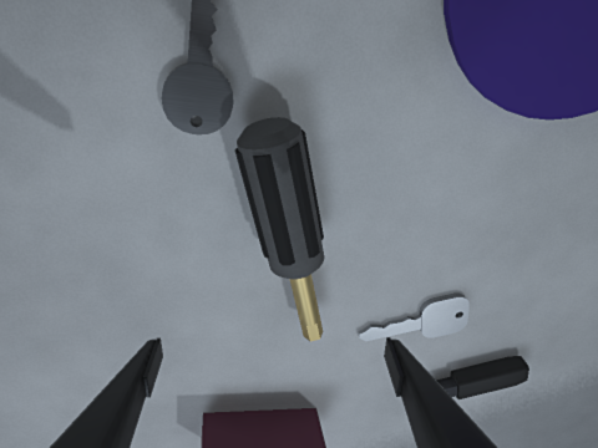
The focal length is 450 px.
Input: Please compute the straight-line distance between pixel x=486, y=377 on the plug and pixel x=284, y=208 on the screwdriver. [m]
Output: 0.157
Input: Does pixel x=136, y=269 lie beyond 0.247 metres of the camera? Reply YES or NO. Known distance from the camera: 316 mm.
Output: YES
